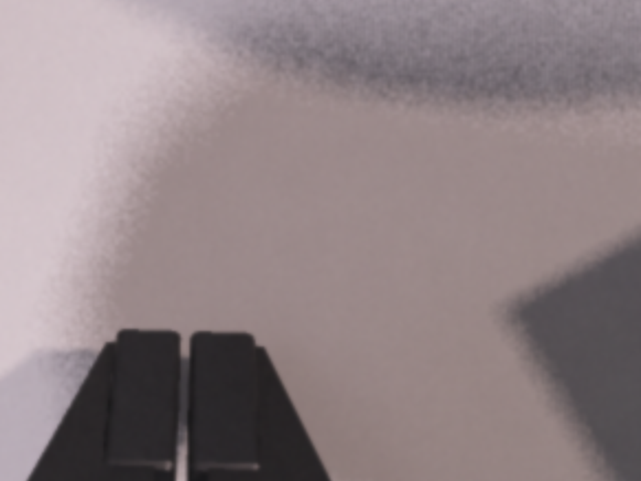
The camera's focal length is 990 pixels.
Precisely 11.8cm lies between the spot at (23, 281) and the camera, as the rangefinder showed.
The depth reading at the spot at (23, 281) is 11.8cm.
